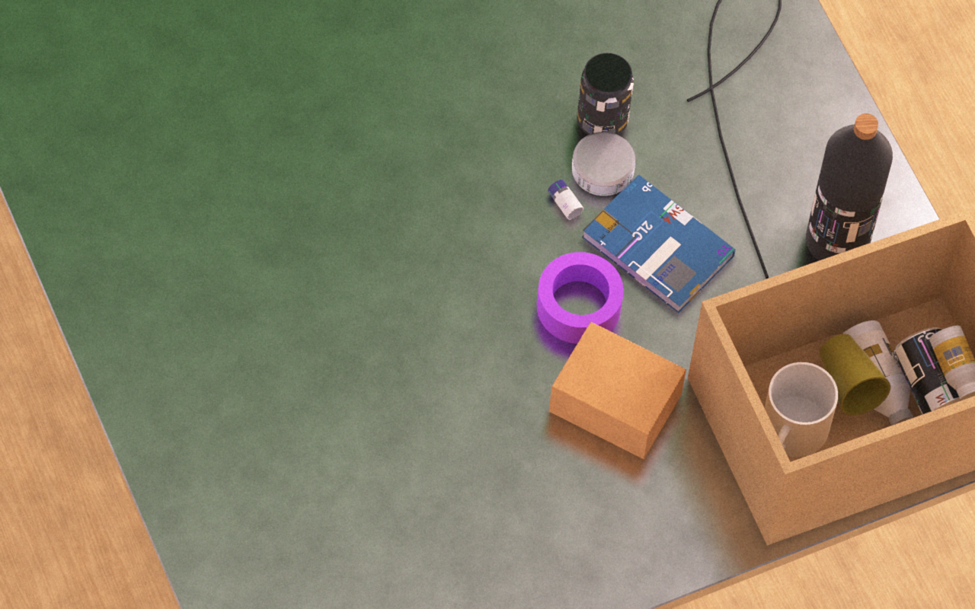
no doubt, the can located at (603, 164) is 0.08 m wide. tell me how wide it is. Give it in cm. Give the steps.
True size = 8.0 cm (as stated)
So the width is 8.0 cm.
